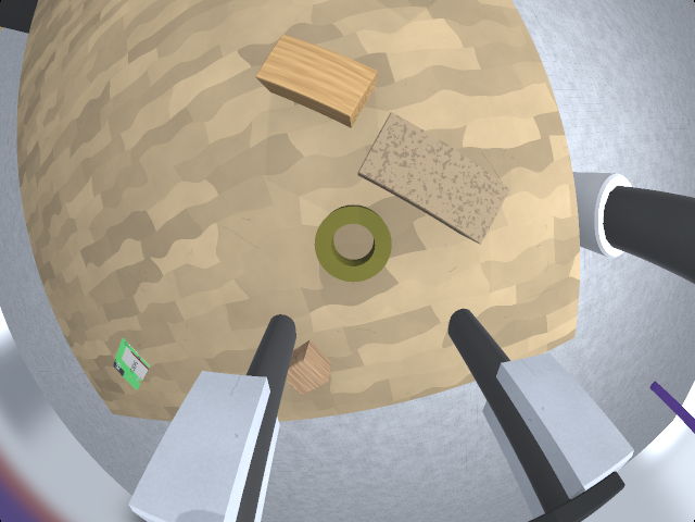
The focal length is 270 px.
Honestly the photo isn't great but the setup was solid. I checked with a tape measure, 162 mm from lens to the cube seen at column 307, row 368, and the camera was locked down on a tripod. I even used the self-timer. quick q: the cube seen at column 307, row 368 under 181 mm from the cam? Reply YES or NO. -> YES
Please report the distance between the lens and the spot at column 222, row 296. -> The depth is 177 mm.
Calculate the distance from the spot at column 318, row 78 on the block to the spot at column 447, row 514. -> Straight line: 2131 mm.
